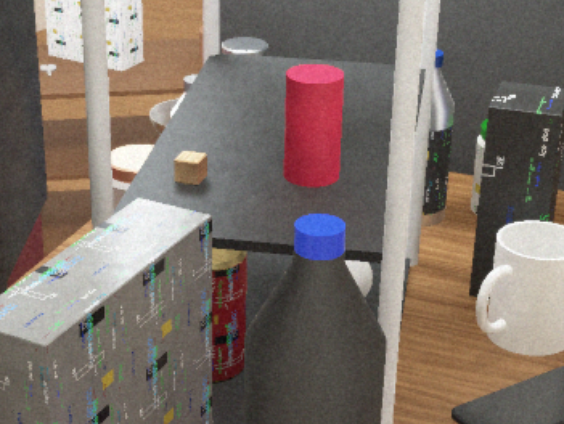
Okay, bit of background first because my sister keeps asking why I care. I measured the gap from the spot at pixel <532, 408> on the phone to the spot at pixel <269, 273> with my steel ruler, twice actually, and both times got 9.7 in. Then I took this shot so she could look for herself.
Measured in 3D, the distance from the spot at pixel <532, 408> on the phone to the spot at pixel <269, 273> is 9.7 in.
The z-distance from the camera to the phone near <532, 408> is 33.5 in.
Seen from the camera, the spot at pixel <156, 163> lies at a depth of 31.7 in.
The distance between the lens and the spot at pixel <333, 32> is 48.4 in.
